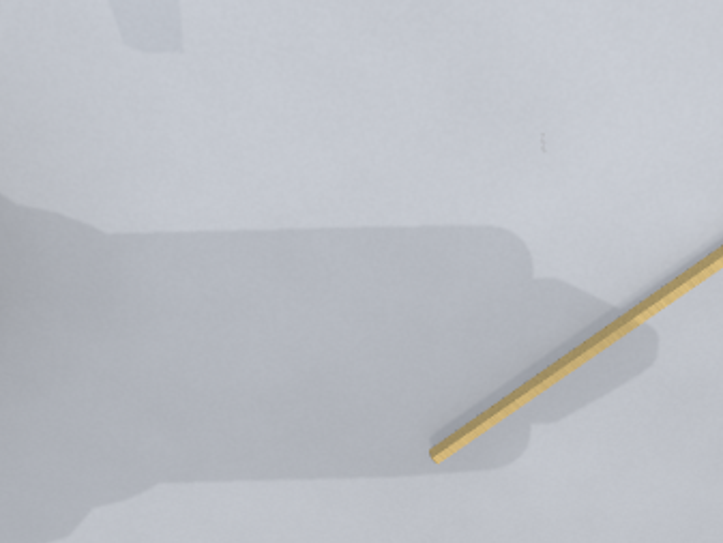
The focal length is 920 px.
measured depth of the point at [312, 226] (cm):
15
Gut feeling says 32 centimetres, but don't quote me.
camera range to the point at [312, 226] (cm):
15
